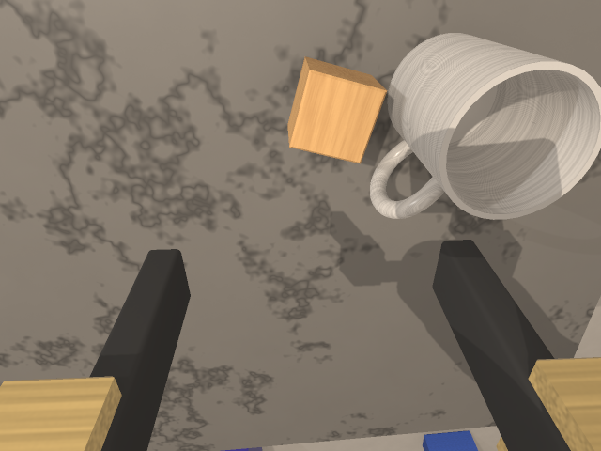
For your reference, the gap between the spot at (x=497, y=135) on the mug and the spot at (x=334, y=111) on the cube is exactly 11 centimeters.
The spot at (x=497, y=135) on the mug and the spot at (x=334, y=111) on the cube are 11 centimeters apart.
